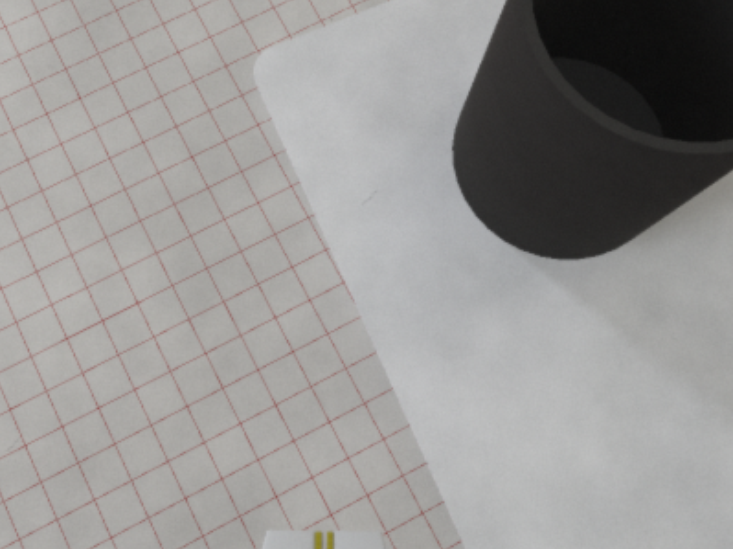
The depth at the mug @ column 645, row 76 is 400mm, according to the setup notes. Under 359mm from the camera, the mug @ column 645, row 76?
No.
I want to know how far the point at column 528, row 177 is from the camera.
322mm.
